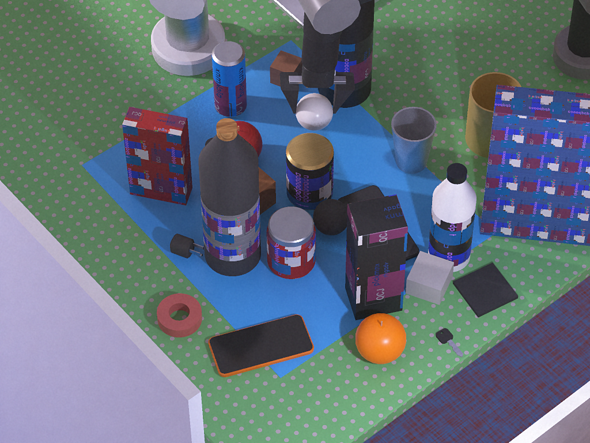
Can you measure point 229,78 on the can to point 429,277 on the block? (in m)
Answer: 0.47
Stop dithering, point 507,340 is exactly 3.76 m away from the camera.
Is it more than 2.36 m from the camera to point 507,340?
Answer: Yes
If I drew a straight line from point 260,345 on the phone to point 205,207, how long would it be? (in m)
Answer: 0.21
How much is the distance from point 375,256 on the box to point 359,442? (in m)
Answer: 0.26
